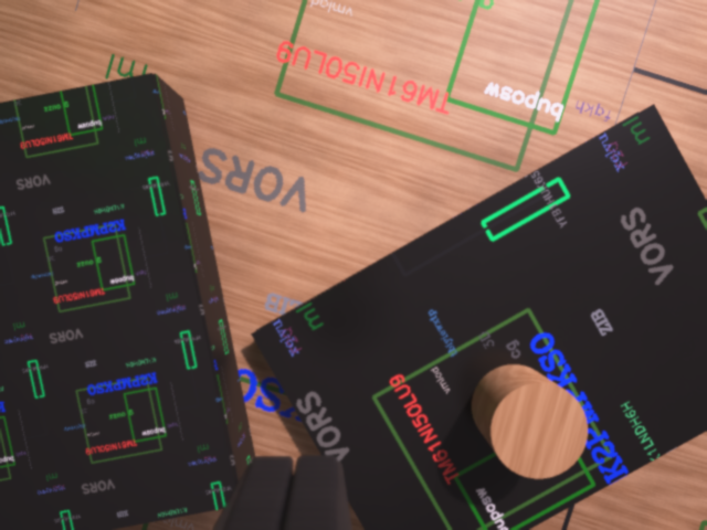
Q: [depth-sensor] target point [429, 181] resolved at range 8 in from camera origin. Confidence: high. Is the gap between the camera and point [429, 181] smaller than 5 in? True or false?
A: false
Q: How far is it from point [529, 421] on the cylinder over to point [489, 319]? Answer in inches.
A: 2
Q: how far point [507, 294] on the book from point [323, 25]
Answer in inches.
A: 6
